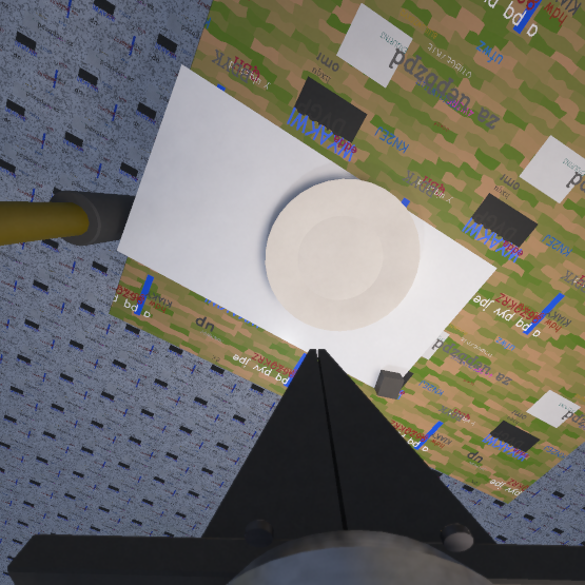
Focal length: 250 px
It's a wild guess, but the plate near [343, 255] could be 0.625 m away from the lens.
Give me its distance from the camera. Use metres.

0.44 m.

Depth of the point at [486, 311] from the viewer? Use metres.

0.465 m.

